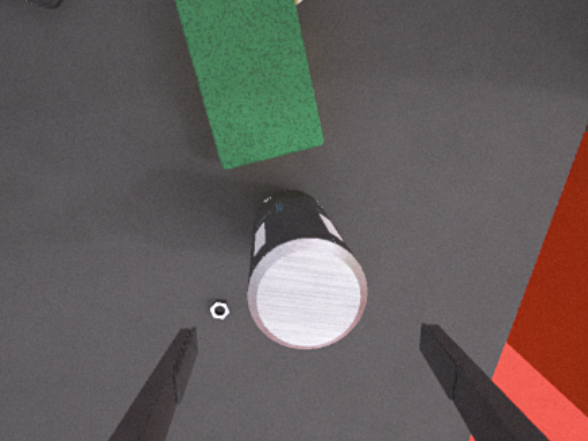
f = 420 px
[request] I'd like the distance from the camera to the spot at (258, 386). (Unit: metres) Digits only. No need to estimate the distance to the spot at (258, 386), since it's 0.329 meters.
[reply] 0.329
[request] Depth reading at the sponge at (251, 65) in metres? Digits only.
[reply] 0.239
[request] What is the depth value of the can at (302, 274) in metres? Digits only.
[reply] 0.172
